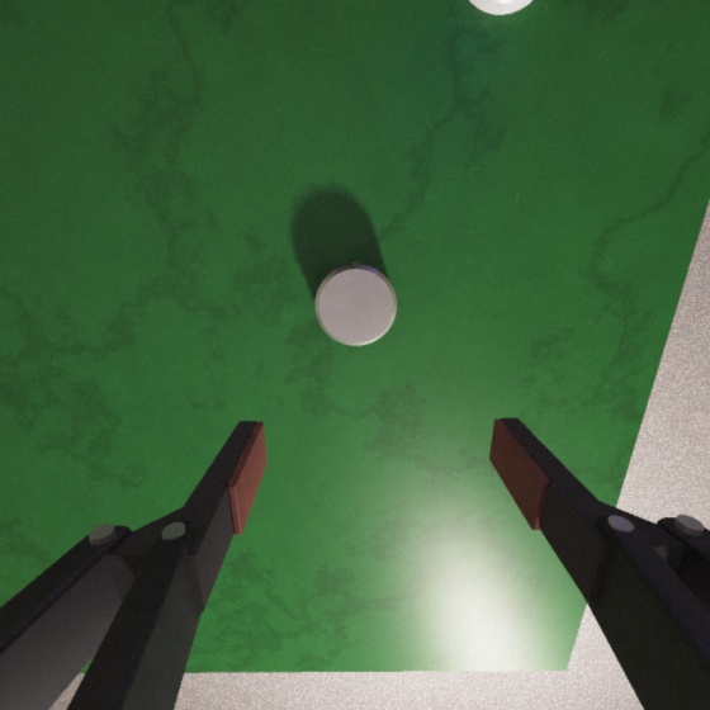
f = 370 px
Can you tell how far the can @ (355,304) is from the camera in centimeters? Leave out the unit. 37.7
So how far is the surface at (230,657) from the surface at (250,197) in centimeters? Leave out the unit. 68.3
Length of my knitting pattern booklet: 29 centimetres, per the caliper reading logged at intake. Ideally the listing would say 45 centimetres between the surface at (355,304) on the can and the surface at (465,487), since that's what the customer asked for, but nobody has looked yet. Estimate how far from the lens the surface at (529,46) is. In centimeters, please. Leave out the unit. 34
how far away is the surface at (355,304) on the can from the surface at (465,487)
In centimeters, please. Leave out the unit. 29.6
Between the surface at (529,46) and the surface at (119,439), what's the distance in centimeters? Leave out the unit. 61.1
